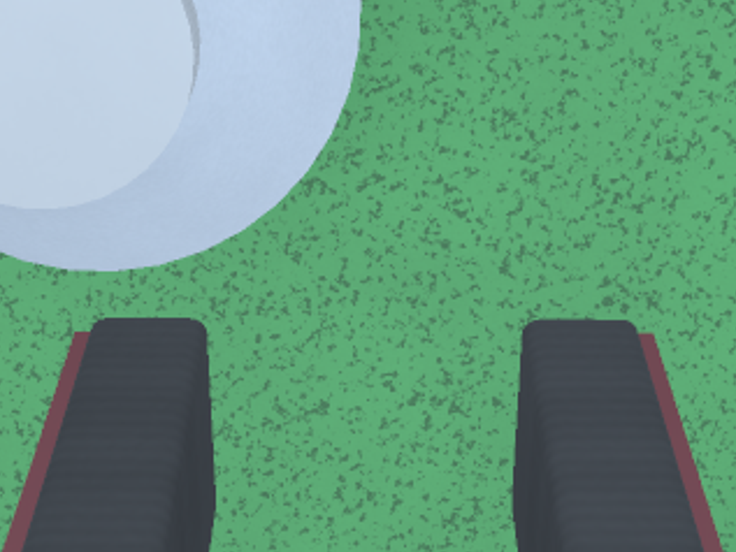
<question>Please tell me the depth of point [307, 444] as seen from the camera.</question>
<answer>Roughly 31.3 centimetres.</answer>
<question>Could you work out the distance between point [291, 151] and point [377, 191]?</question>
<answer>It's about 11.5 centimetres.</answer>
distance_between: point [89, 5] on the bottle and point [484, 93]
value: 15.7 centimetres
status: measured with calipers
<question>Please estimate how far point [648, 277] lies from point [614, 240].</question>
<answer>Straight line: 1.1 centimetres.</answer>
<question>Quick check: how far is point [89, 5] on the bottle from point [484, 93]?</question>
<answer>The stated value is 15.7 centimetres.</answer>
